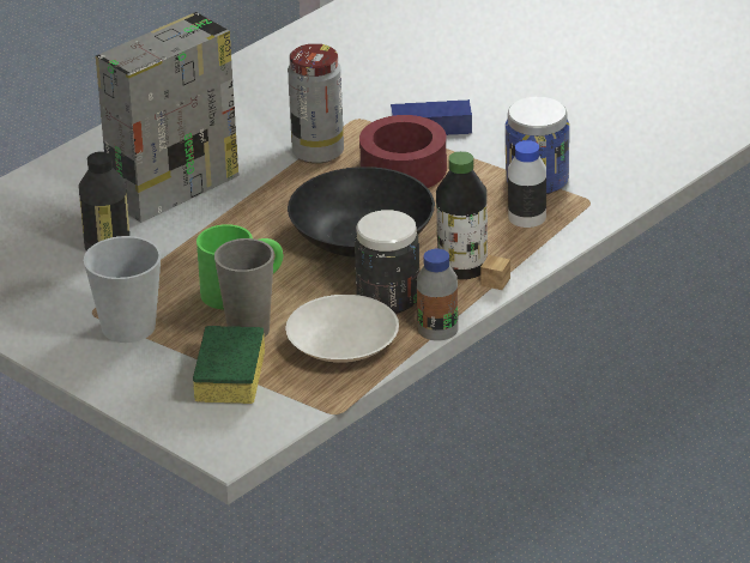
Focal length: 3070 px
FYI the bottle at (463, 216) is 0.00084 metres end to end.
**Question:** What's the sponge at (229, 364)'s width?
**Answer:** Around 0.07 metres.

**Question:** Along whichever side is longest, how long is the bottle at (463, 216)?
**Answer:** I think there's been a mix-up: it looks like 0.16 metres, not 0.00084 metres.

